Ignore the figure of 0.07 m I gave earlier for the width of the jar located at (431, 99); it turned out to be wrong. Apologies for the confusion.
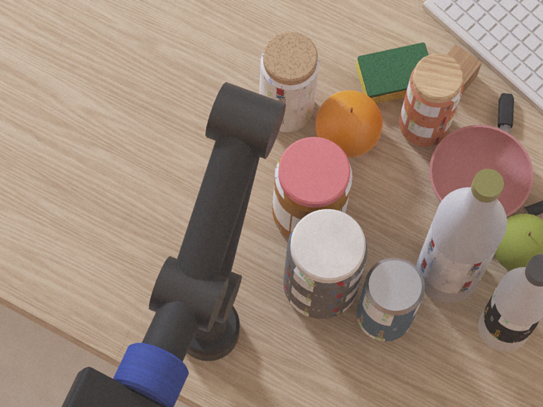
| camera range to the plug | 1.84 m |
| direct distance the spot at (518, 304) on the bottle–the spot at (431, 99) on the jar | 0.26 m |
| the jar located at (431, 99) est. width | 0.06 m |
